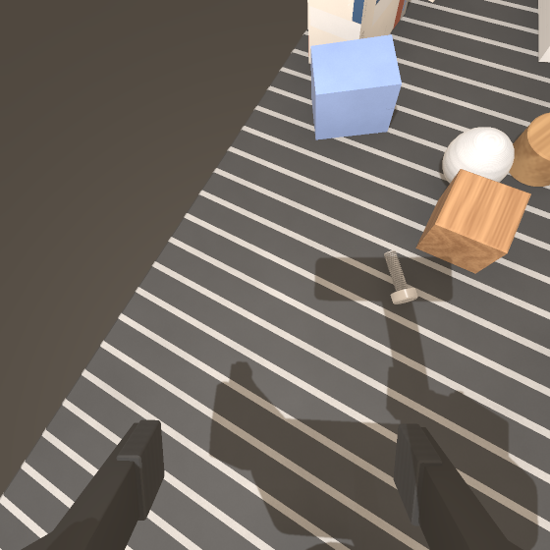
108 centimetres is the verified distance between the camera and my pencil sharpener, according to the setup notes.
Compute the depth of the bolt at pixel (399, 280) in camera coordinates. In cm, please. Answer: 20.9 centimetres
